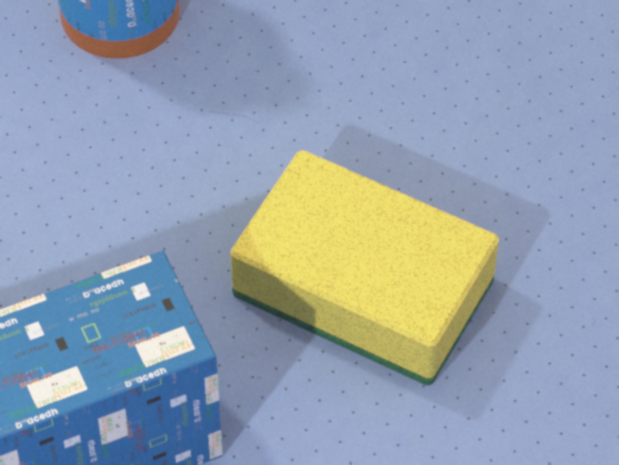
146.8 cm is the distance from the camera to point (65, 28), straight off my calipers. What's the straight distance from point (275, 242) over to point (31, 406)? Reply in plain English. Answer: Between point (275, 242) and point (31, 406), the distance is 19.9 cm.
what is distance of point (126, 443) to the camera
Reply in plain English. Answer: Relative to the camera, point (126, 443) sits at a depth of 124.5 cm.
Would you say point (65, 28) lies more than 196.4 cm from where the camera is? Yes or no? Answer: No.
